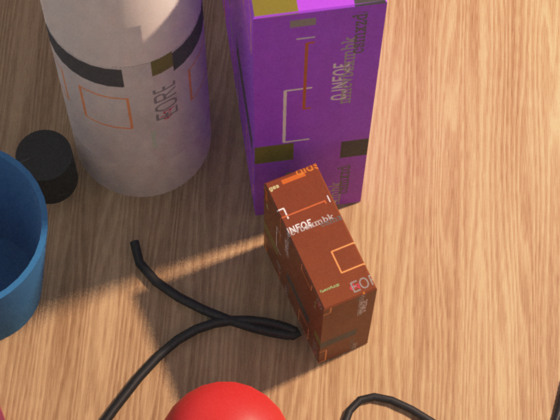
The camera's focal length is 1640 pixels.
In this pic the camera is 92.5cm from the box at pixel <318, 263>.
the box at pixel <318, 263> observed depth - 92.5cm
